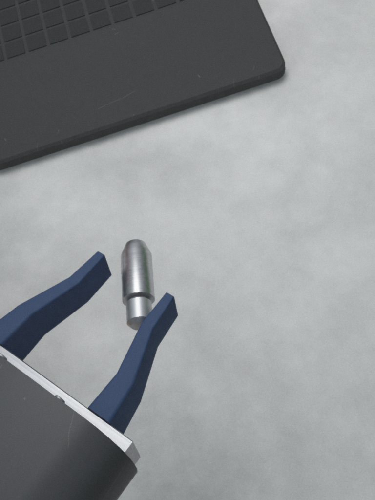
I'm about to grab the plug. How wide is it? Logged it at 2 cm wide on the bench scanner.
2 cm
